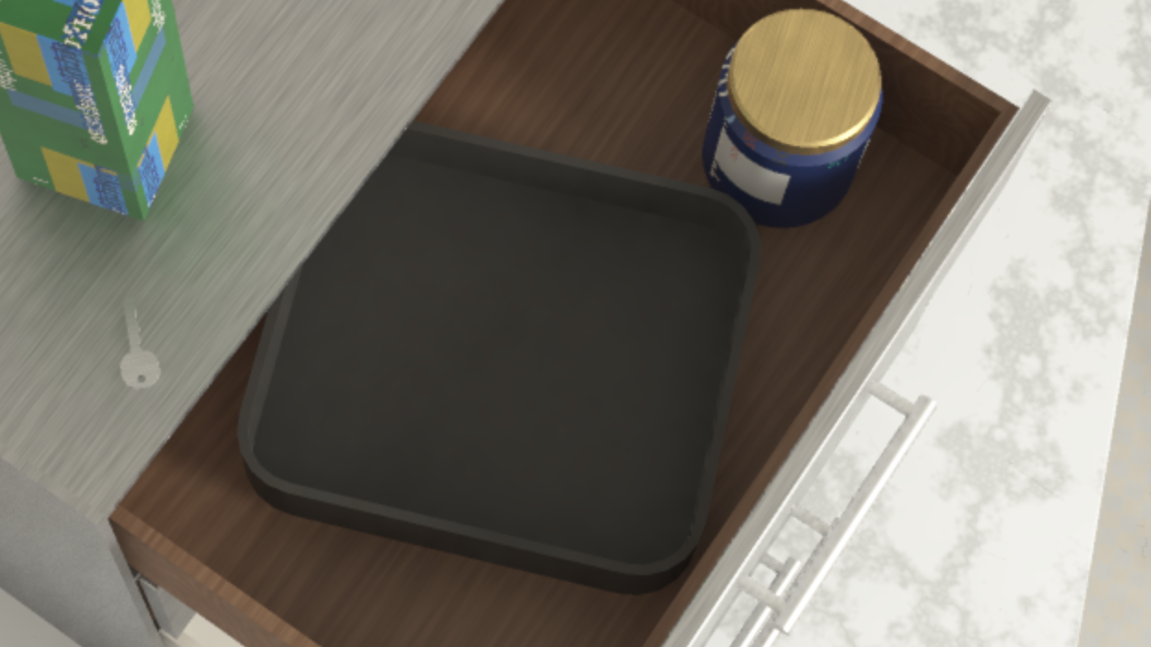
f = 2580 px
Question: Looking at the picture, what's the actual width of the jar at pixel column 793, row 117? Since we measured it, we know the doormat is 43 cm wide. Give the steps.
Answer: Distance from the camera ≈ 136.6 cm
Edges: (718, 87), (865, 148)
Apparent span = sqrt((865 - 718)^2 + (148 - 87)^2) = 159 px
Real span = distance from the camera * apparent span / focal length = 136.6 * 159 / 2580 = 8.4 cm
